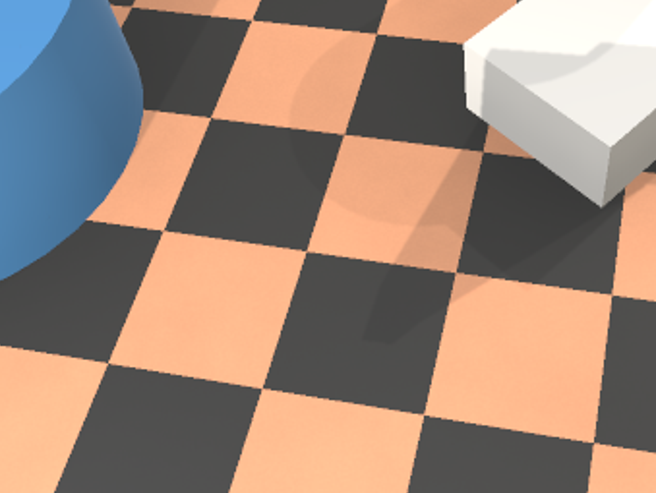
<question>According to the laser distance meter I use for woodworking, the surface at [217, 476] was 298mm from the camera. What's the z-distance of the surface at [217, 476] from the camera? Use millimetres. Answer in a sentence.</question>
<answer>The camera is 298mm from the surface at [217, 476].</answer>
